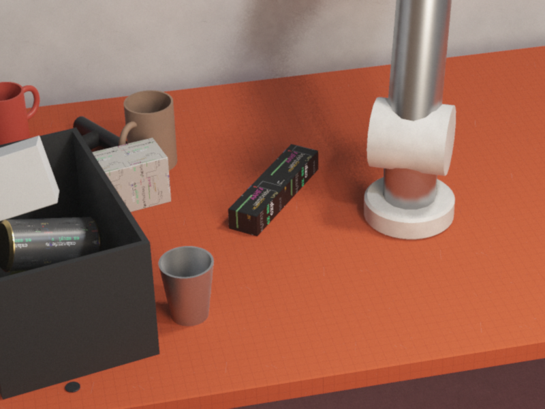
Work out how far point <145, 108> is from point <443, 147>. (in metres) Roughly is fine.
About 0.5m.
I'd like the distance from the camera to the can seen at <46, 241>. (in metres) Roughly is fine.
Its depth is about 1.7m.
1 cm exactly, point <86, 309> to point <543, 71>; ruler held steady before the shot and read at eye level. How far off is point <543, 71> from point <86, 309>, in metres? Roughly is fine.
That 1 cm doesn't fit this picture. I'd estimate 1m.
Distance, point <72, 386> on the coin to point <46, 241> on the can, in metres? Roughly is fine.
They're about 0.2m apart.
